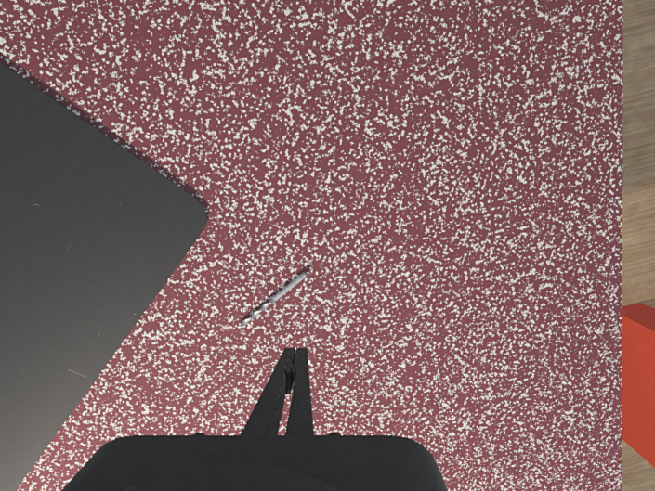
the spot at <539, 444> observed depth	30.3 centimetres
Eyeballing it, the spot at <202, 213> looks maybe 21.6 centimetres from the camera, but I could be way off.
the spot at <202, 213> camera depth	22.7 centimetres
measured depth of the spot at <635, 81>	110.8 centimetres
